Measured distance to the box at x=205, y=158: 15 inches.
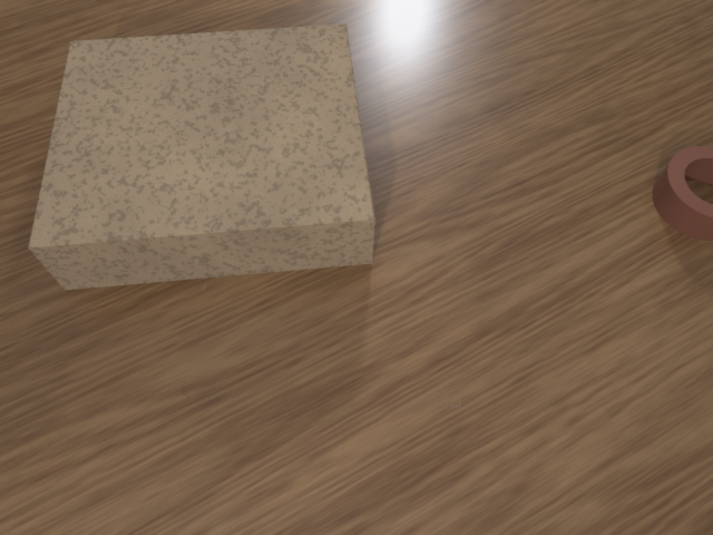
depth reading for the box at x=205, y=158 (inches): 15
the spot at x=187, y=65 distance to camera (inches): 17
